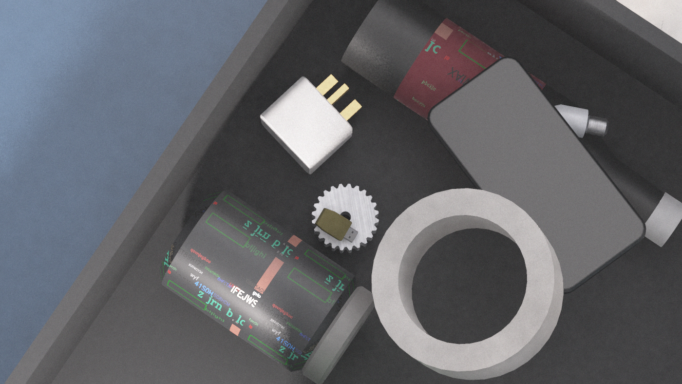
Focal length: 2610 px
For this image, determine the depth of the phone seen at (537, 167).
Approximately 158 centimeters.
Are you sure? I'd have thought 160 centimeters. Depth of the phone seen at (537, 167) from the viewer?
It's roughly 158 centimeters from the lens.
